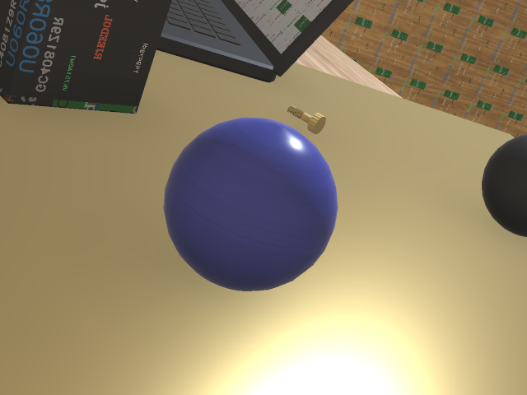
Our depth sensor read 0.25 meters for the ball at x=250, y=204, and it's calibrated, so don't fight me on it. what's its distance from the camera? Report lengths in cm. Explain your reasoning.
Depth = 25.0 cm, as given
Answer: 25.0 cm
